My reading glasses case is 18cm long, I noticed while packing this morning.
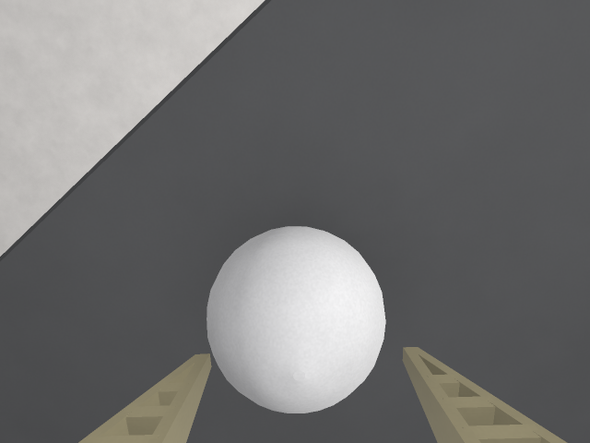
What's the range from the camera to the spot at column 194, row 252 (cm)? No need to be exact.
13cm
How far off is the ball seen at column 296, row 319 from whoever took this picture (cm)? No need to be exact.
7cm
